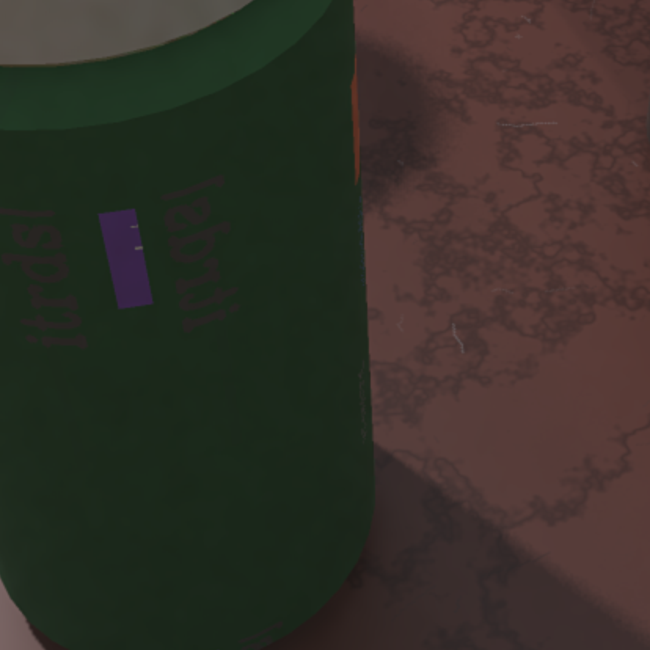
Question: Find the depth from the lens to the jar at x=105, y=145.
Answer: about 6.8 inches

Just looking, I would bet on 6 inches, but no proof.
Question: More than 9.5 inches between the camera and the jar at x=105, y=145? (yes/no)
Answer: no

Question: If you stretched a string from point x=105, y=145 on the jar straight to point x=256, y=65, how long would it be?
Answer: about 0.8 inches

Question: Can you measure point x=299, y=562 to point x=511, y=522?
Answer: about 1.9 inches

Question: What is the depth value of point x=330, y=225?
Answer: about 8.1 inches

